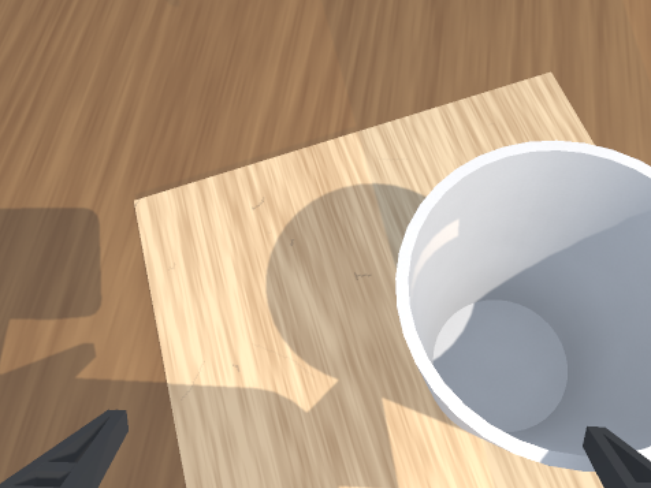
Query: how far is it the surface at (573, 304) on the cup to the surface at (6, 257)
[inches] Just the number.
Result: 9
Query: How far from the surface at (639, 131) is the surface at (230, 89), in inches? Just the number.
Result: 8
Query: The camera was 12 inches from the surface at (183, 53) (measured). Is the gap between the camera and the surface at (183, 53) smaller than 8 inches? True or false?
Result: false
